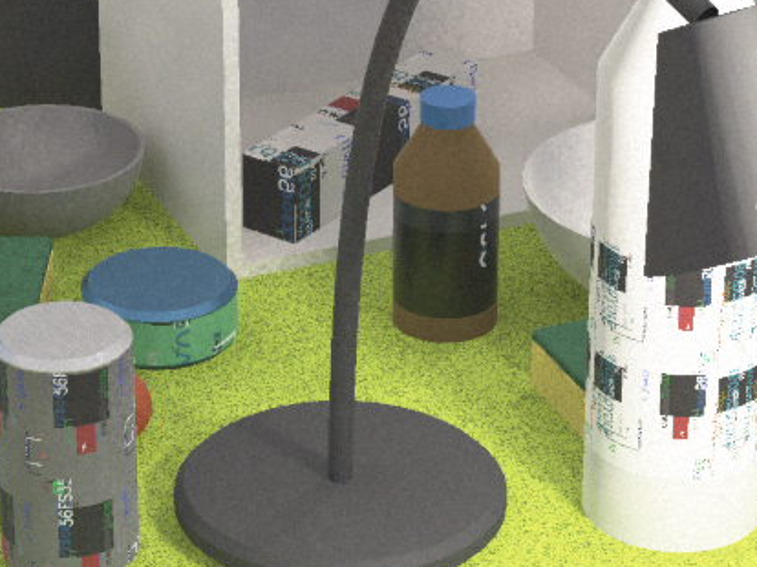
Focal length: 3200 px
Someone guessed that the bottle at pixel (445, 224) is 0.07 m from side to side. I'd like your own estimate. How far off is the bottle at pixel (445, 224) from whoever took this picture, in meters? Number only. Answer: 1.7
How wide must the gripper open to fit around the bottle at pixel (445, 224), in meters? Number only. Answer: 0.06
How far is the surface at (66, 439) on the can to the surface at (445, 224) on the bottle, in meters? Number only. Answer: 0.31
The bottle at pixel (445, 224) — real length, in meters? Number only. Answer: 0.14
